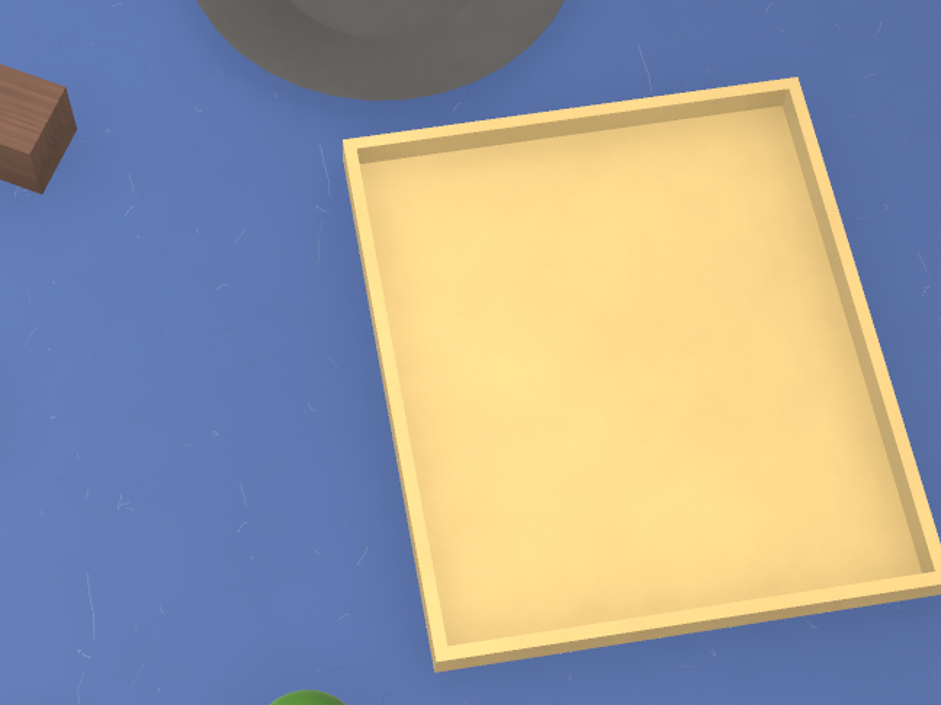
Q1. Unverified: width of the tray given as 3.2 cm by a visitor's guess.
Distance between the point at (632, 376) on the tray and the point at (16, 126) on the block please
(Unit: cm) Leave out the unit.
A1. 32

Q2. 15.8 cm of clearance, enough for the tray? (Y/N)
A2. N.

